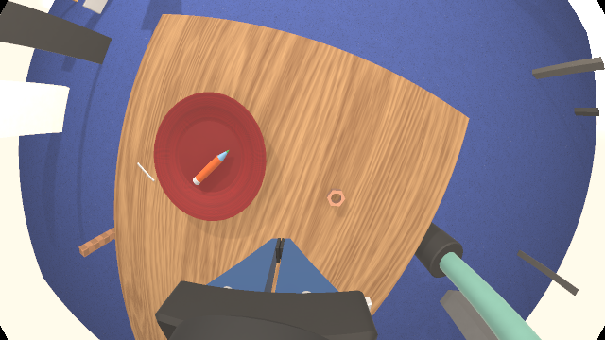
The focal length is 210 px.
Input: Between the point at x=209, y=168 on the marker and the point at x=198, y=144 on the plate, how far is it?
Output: 4.9 cm
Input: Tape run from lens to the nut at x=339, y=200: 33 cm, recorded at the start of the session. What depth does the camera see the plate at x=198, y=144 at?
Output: 32.7 cm
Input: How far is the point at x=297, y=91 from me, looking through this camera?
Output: 31.4 cm
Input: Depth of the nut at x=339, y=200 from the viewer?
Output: 33 cm
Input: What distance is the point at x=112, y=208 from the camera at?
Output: 112.6 cm
